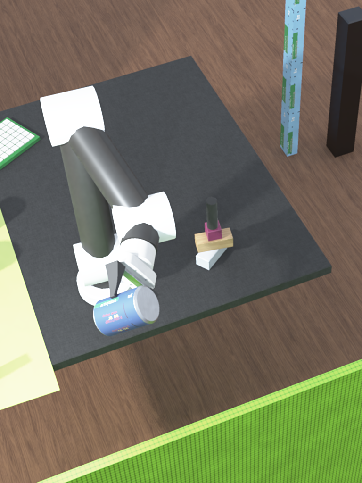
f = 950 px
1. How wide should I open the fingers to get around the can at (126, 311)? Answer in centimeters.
7
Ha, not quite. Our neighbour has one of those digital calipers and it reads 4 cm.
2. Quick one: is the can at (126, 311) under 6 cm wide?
yep
